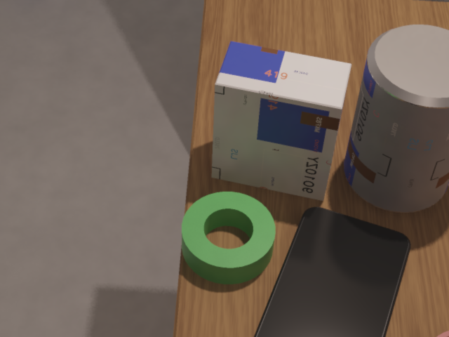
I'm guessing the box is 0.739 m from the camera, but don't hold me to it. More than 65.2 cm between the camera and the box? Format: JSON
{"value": false}
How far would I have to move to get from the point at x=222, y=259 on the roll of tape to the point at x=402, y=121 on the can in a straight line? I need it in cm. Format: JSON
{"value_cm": 13.9}
